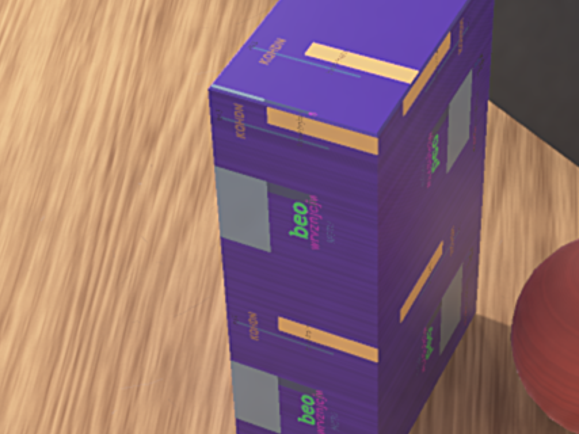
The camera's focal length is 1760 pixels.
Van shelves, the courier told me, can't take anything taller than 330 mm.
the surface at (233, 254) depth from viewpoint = 594 mm
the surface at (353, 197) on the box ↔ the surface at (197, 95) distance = 278 mm
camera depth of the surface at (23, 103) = 816 mm
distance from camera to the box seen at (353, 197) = 550 mm
